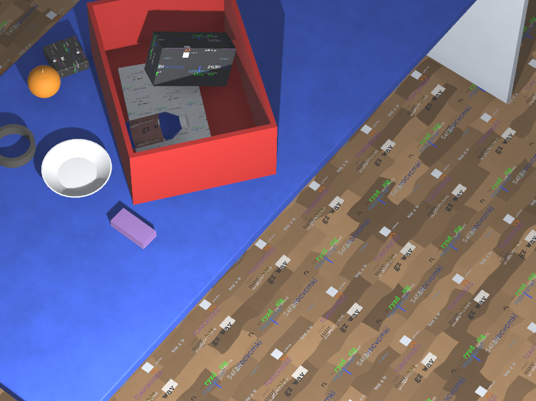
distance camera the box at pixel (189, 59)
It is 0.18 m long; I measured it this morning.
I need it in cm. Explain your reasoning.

Physical size: about 18.0 cm, as given
Endpoints: (147, 58), (233, 59)
Apparent size = sqrt((233 - 147)^2 + (59 - 58)^2) = 86 px
Focal length: about 2130 px
Distance = focal length * physical size / apparent size = 2130 * 18.0 / 86 = 445.8 cm
